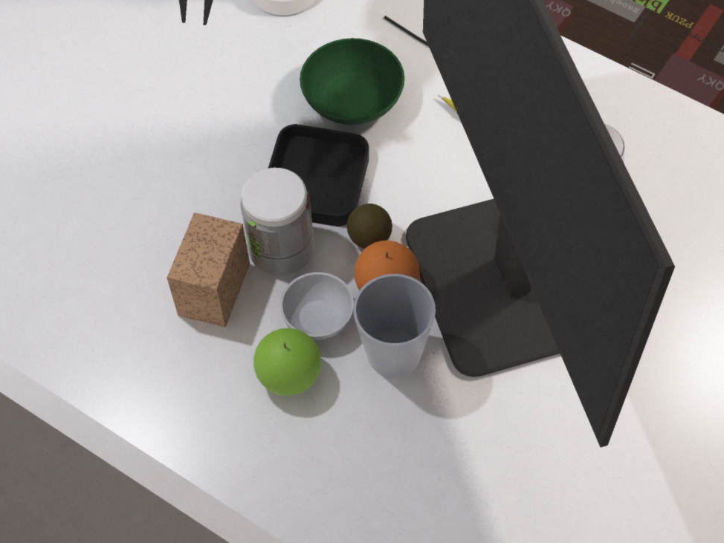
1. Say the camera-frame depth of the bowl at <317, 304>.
4.9 ft
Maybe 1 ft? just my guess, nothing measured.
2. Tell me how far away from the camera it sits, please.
4.9 ft
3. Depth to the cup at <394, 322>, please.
4.8 ft
